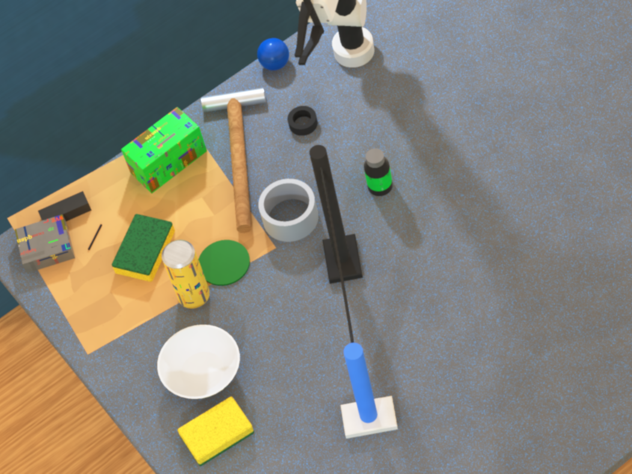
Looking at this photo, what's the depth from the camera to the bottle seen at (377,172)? 2.8 meters
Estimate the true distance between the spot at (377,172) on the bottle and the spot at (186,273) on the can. 0.36 meters
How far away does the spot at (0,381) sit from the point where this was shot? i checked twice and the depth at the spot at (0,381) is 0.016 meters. It looks closer to 3.59 meters, so I'd double-check that 0.016 meters.
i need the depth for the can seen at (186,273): 2.69 meters
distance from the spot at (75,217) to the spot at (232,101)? 0.34 meters
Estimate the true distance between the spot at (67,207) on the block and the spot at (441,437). 0.77 meters
